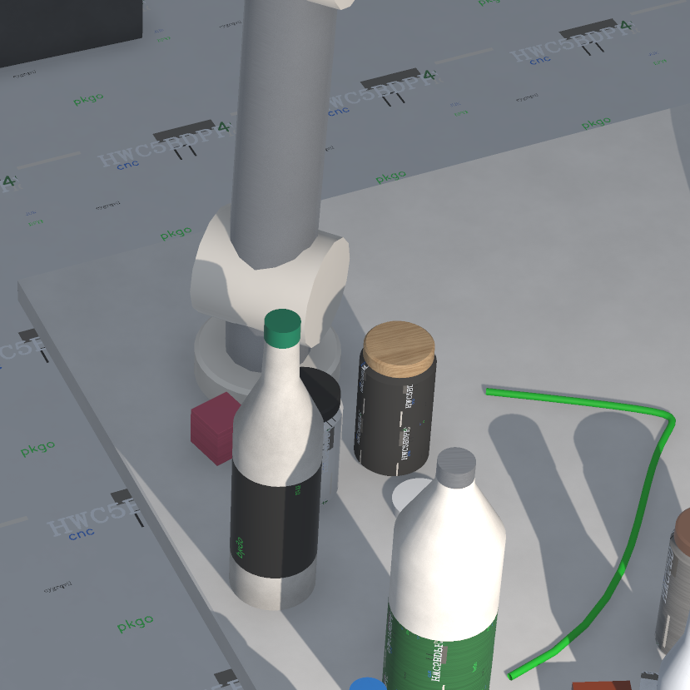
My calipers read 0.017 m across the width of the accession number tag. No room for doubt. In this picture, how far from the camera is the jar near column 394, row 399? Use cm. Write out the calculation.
True span ≈ 6.8 cm
Endpoints: (357, 395), (433, 401)
Span in pixels = √((433 - 357)² + (401 - 395)²) = 76 px
Focal length ≈ 3090 px
Depth = focal length · true span / span in pixels = 3090 · 6.8 / 76 = 276.5 cm
